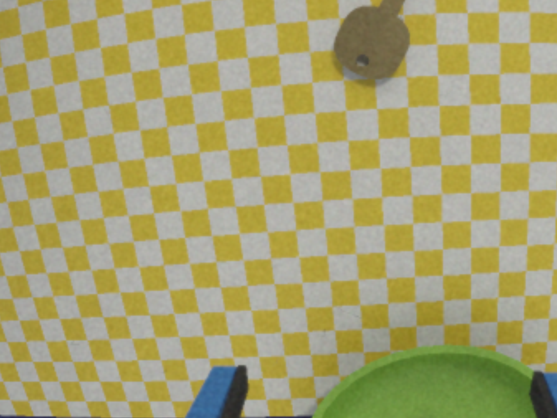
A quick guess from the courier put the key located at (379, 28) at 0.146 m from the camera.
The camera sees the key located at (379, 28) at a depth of 0.182 m.
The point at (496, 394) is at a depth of 0.215 m.
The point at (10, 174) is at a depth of 0.217 m.
